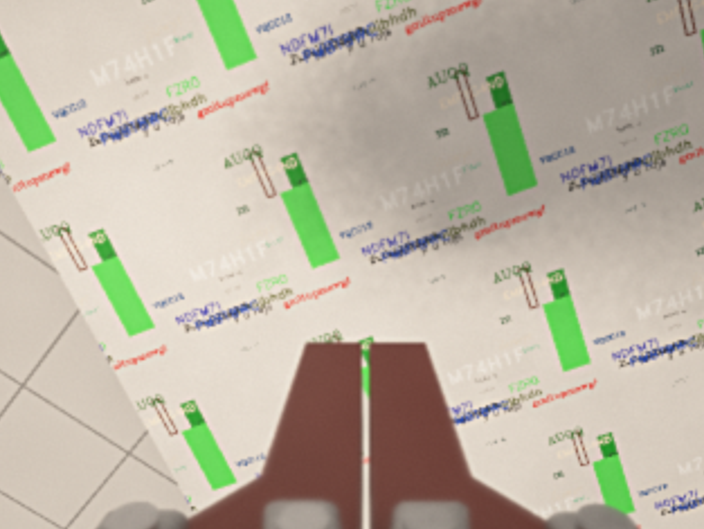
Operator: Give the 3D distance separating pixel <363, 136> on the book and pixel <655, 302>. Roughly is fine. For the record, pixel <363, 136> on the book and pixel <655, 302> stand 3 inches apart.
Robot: The 3D distance between pixel <363, 136> on the book and pixel <655, 302> comes to 3 inches.
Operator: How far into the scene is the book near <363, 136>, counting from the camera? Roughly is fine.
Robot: The range from the camera to the book near <363, 136> is 5 inches.
